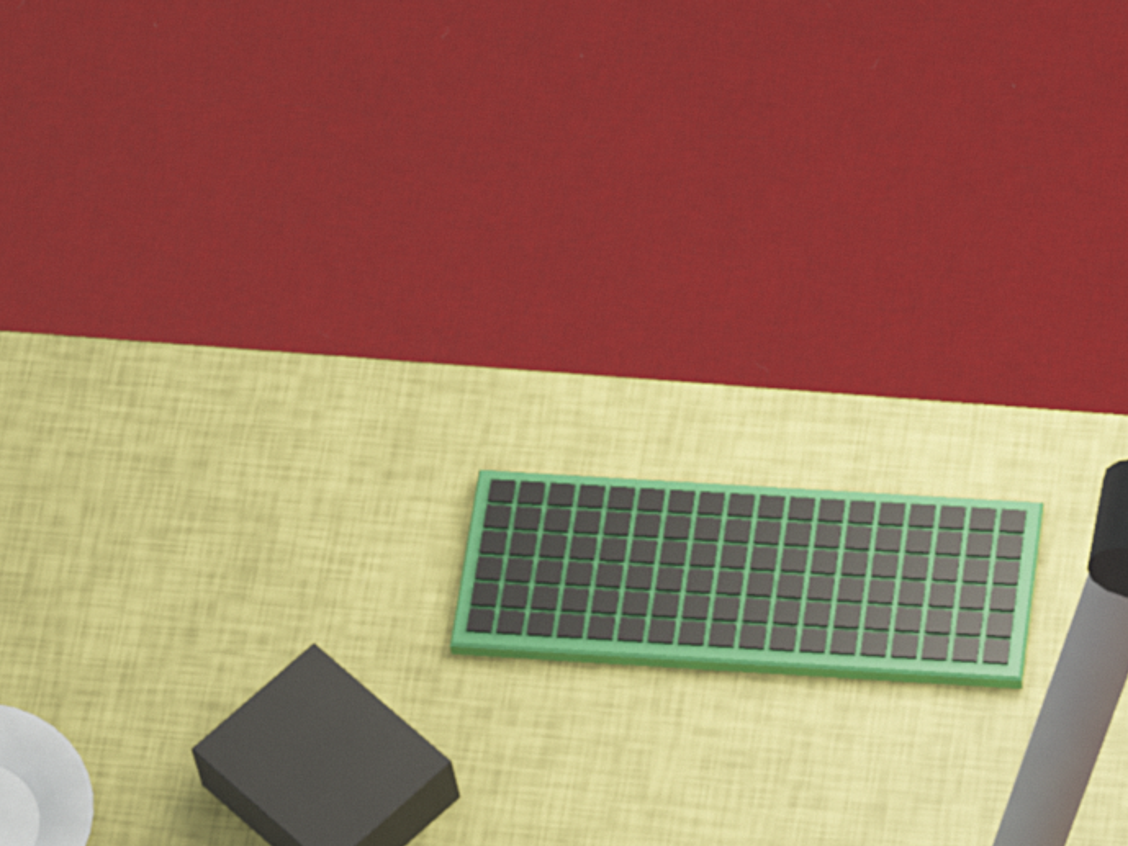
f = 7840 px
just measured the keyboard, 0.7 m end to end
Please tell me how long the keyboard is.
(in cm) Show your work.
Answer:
True span = 70.0 cm (from the question)
No estimate is needed, so the answer is 70.0 cm.
